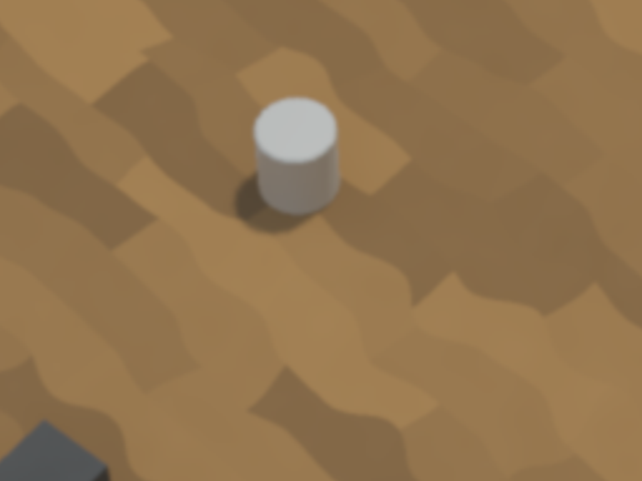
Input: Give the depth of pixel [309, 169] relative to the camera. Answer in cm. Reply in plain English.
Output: 105.9 cm or so.
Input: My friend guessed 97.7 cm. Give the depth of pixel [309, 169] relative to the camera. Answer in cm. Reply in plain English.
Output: Close to 105.9 cm.
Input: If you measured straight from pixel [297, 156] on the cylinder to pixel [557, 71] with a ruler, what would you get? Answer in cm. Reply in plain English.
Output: It's about 10.4 cm.
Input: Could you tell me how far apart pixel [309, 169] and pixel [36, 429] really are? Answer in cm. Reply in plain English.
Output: Straight line: 12.8 cm.
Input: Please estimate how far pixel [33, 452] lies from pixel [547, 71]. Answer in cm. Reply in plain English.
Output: 22.9 cm
